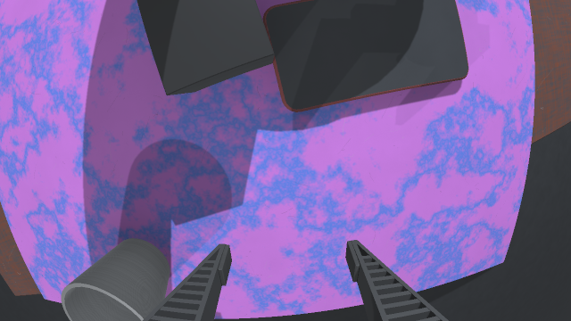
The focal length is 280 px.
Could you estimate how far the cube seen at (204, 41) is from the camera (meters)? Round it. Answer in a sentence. It's roughly 0.12m from the lens.
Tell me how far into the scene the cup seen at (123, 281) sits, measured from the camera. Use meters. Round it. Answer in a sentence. That's 0.15m.
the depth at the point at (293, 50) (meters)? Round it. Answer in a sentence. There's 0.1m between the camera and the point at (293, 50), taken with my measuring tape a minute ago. It's 0.1m away.
